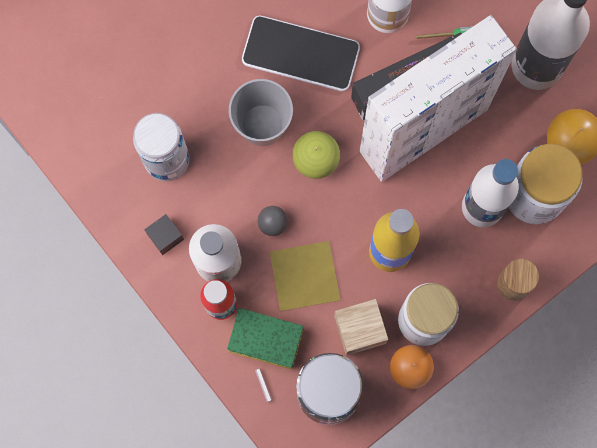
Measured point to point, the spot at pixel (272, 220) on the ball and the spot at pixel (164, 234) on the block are 0.15 m apart.
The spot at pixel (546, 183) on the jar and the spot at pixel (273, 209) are 0.38 m apart.
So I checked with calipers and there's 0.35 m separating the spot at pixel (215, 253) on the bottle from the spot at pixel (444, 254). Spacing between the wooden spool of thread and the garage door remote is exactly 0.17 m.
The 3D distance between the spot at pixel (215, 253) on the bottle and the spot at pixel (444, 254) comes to 0.35 m.
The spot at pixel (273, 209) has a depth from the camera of 1.96 m.
